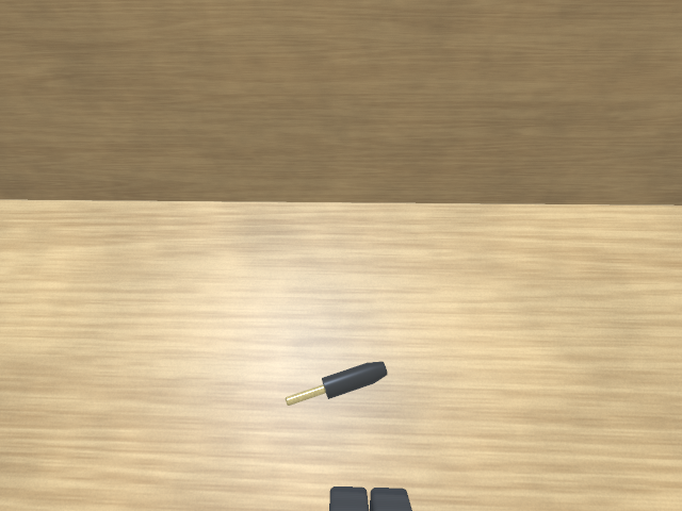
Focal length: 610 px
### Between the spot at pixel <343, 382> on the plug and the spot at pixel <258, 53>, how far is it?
About 38.2 cm

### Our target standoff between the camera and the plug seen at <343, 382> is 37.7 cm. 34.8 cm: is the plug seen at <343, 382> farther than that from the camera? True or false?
False

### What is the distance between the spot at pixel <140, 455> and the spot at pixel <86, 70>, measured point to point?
About 44 cm

